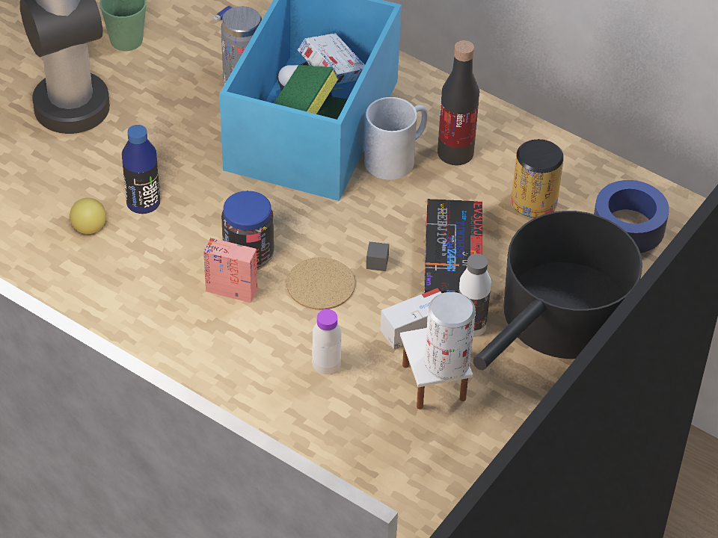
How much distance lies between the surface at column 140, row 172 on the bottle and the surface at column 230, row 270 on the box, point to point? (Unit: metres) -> ~0.23 m
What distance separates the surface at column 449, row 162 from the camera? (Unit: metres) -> ~3.16 m
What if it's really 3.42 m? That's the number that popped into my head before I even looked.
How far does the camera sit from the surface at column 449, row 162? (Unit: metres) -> ~3.16 m
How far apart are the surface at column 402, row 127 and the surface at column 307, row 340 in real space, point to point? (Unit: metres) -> ~0.44 m
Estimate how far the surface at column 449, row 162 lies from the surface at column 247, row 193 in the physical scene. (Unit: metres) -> ~0.38 m
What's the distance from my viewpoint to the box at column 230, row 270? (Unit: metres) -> ~2.91 m
